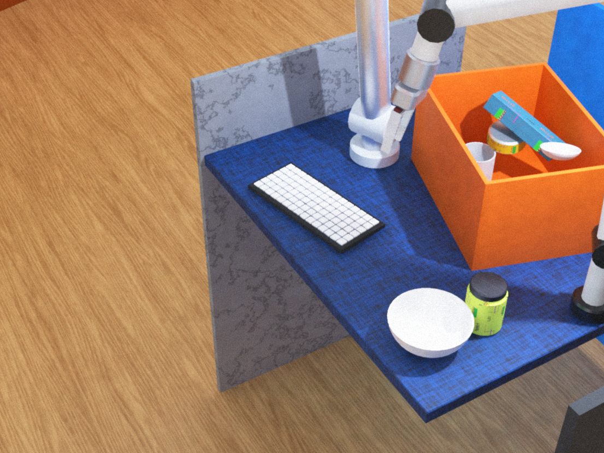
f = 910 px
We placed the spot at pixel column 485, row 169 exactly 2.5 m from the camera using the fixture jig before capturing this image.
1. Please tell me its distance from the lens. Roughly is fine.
2.5 m
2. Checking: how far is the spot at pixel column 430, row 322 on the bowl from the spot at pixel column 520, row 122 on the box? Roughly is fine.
0.6 m
